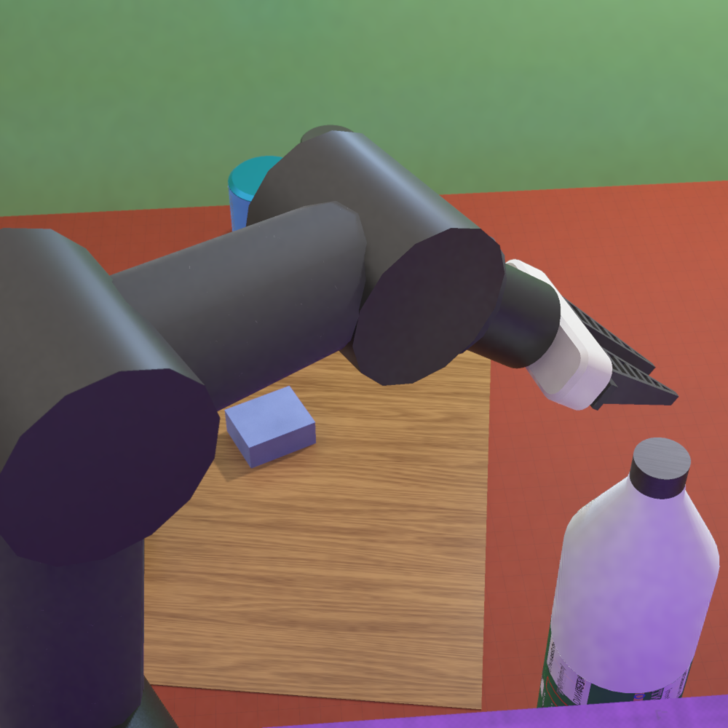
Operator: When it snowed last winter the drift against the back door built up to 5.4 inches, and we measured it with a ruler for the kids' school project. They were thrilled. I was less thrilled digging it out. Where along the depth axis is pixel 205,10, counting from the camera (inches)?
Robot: 54.2 inches
